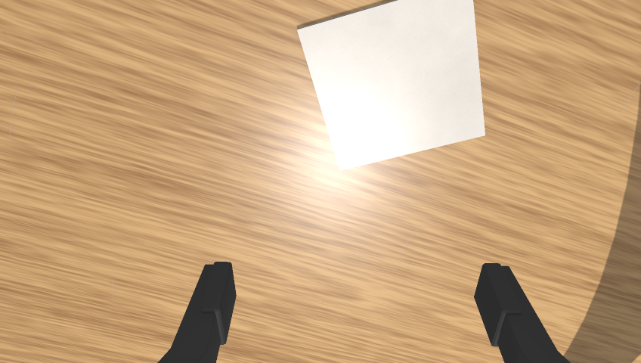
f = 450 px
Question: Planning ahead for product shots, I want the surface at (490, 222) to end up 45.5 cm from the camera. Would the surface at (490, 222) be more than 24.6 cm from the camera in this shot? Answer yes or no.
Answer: yes

